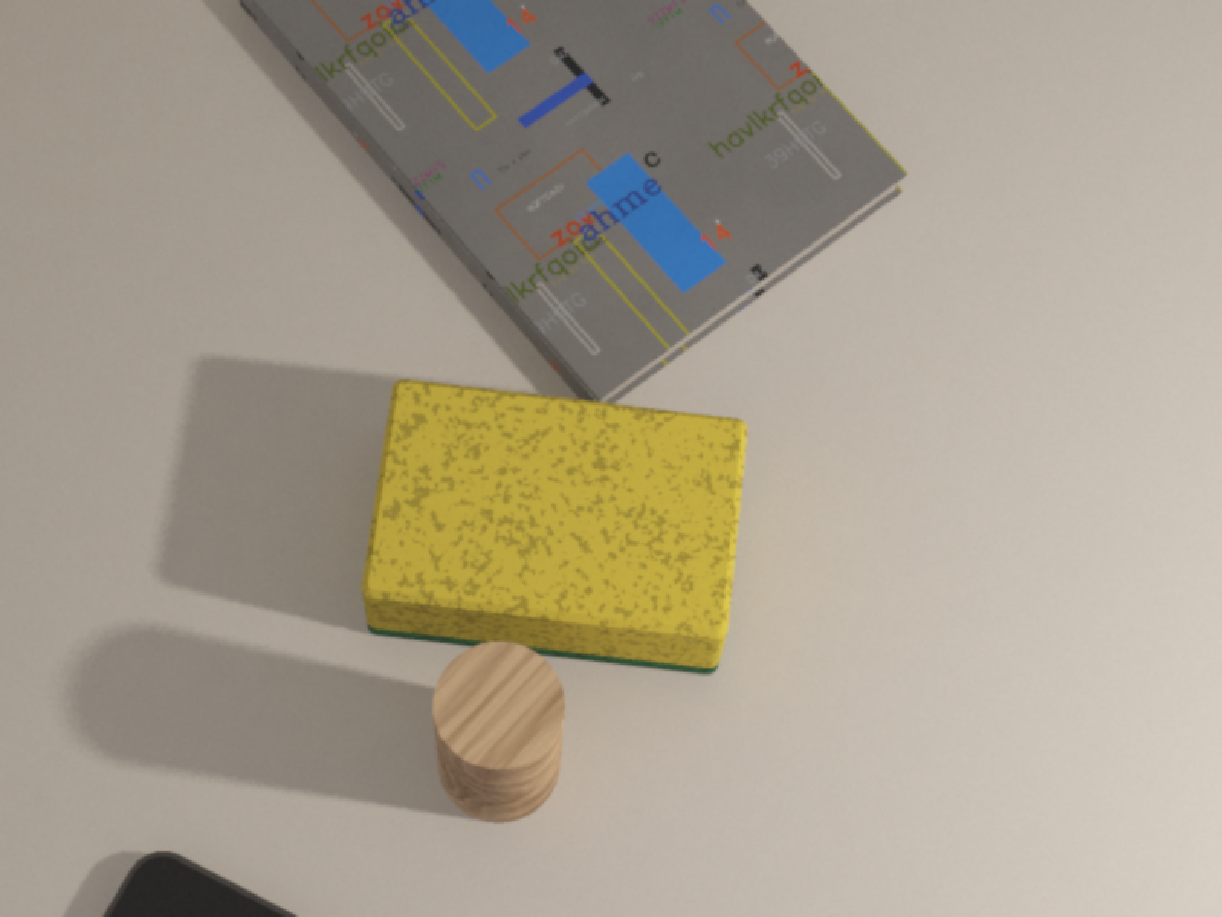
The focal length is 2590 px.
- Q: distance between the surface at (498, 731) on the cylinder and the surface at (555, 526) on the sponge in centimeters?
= 7.4
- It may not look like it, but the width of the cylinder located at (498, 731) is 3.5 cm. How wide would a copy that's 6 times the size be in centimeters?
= 21
